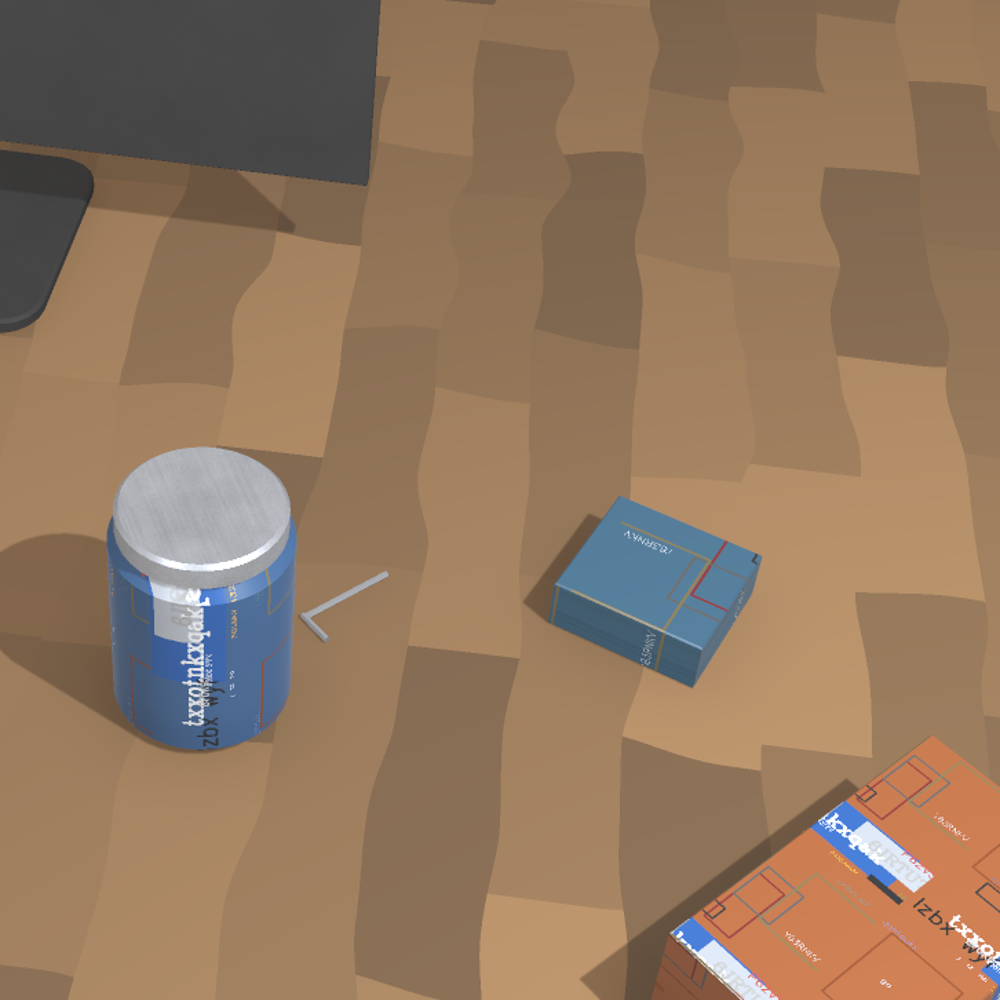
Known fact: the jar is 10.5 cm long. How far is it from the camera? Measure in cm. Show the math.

Physical span ≈ 10.5 cm (your figure)
Endpoints: (201, 448), (201, 748)
Span in the image = 748 − 448 = 300 px
Focal length ≈ 2010 px
Depth = focal length × physical span / span in the image = 2010 × 10.5 / 300 = 70.3 cm
